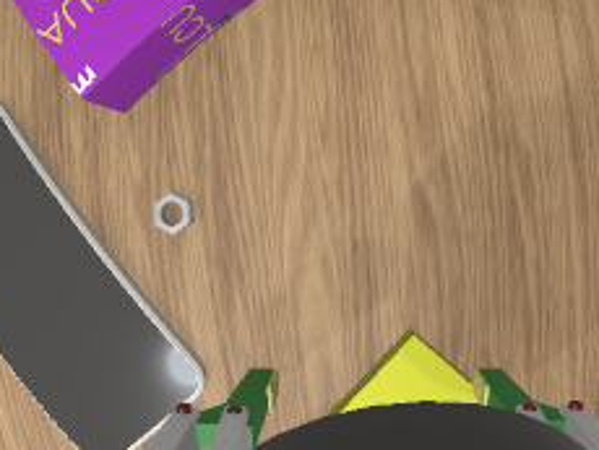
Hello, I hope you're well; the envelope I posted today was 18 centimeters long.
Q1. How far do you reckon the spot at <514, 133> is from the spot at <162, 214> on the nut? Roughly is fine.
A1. Approximately 13 centimeters.

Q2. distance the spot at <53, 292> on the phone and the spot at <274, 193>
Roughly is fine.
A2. Approximately 9 centimeters.

